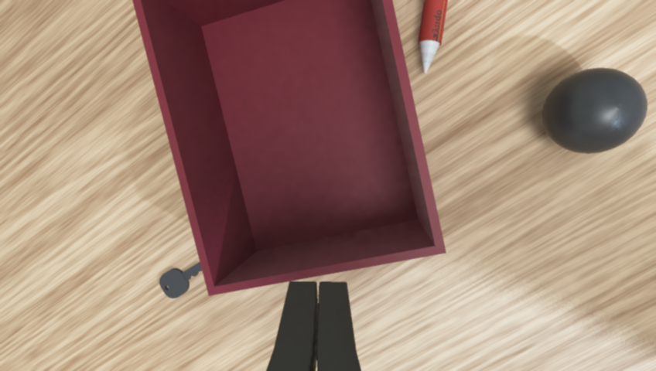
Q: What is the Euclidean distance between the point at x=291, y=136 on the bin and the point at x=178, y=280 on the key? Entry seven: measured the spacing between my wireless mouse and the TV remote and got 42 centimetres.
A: Approximately 15.5 centimetres.
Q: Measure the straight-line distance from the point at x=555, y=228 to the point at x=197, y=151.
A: Approximately 25.5 centimetres.
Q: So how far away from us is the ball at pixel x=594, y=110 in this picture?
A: Approximately 19.8 centimetres.
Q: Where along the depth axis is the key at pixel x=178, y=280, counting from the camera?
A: Approximately 29.6 centimetres.
